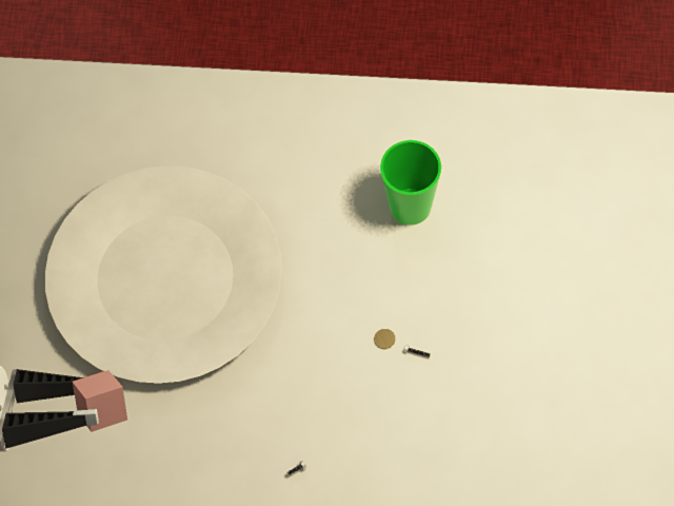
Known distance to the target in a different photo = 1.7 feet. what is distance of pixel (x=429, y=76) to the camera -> 9.9 feet
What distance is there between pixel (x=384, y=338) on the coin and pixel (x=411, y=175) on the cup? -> 0.6 feet
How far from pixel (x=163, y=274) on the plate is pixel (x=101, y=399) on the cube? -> 1.5 feet
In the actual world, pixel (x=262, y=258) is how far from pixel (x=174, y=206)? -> 0.4 feet
